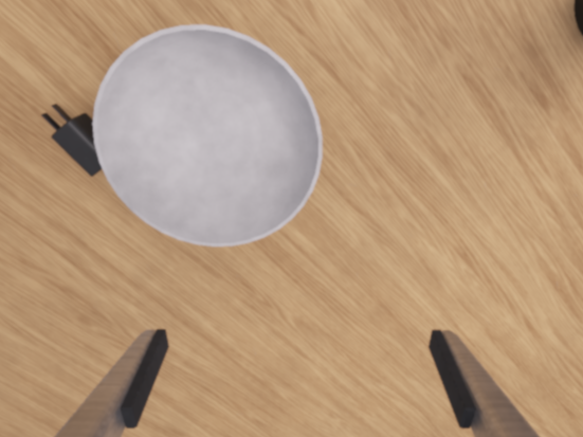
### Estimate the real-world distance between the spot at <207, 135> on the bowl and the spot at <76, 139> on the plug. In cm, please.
10.5 cm.

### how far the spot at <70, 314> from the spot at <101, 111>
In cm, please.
26.5 cm.

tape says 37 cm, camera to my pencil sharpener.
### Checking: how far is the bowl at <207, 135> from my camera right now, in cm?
35.2 cm.

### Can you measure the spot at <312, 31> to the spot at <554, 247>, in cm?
32.9 cm.

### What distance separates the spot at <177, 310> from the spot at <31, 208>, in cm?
17.7 cm.

